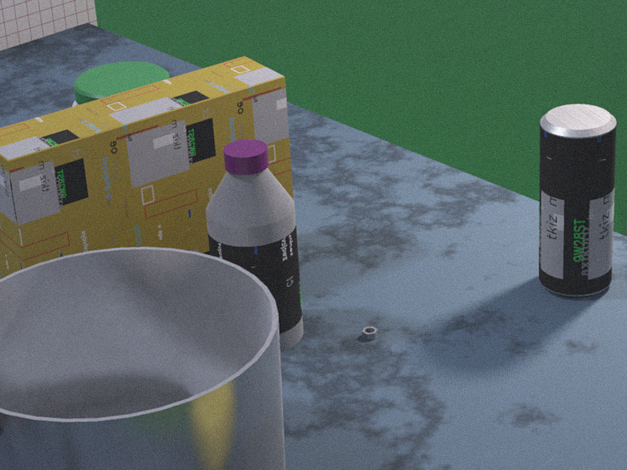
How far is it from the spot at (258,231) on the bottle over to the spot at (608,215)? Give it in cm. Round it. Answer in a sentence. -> I'd say 26 cm.
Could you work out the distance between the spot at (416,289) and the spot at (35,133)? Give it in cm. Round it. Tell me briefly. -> Roughly 30 cm.
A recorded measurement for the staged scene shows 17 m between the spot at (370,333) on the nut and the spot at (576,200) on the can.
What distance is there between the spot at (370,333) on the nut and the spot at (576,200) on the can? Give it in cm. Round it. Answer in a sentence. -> It looks closer to 17 cm, so I'd double-check that 17 m.
